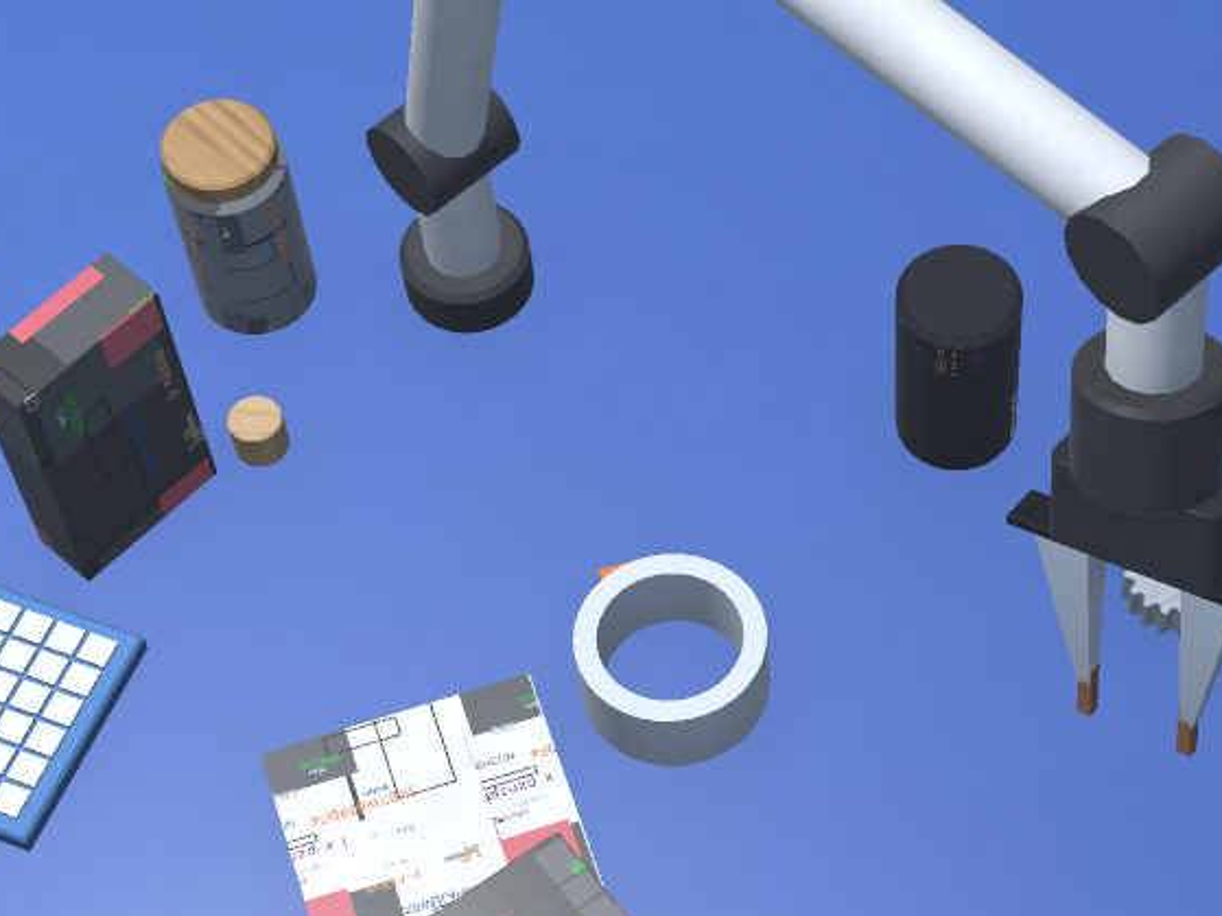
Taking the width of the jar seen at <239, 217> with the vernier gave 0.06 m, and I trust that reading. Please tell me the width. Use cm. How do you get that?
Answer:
Real size ≈ 6.0 cm (from the question)
There's nothing to calculate: the width is 6.0 cm.
